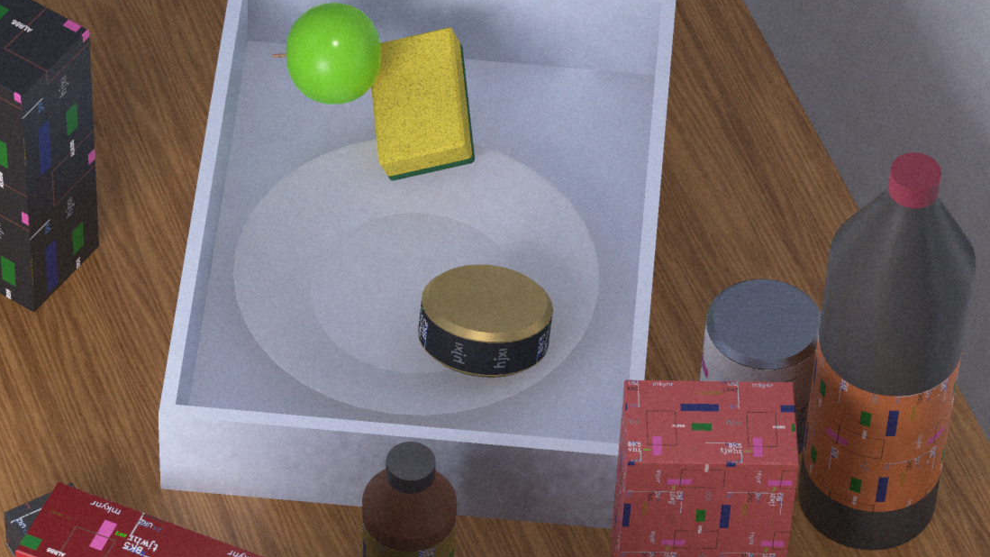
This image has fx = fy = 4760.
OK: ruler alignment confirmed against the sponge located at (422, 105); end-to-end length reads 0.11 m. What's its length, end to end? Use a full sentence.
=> The overall length of the sponge located at (422, 105) works out to 0.11 m.
